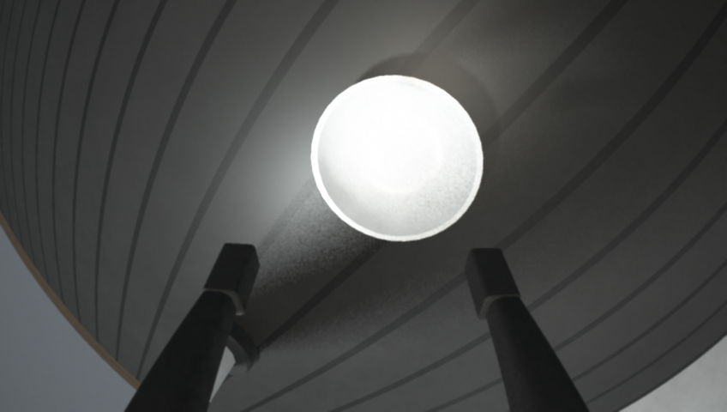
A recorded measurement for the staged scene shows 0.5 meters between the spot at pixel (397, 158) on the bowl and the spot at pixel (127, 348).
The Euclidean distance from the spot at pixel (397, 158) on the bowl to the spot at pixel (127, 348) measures 0.5 meters.
